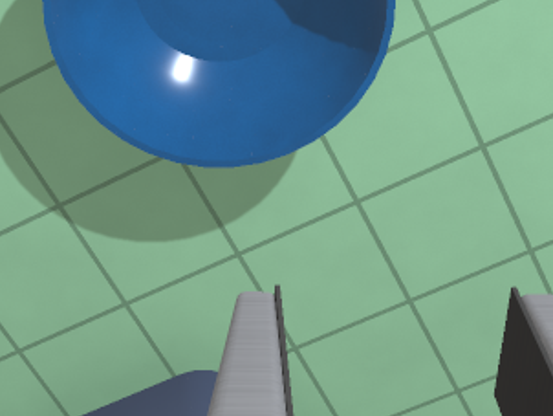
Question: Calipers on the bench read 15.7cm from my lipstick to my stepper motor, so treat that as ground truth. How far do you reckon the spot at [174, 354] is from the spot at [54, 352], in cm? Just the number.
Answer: 5.8

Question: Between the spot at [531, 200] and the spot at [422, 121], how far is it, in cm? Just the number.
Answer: 6.4

